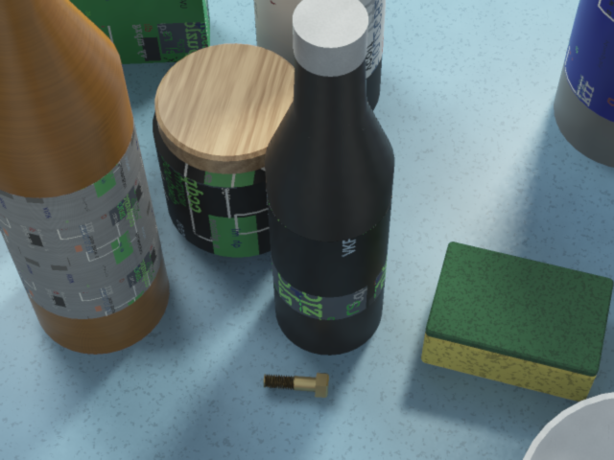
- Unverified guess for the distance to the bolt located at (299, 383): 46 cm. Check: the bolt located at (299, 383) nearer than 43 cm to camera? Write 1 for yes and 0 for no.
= 0
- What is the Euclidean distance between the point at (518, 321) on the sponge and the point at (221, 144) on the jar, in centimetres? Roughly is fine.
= 18
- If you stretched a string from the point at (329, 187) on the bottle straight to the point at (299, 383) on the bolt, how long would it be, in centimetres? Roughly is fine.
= 15
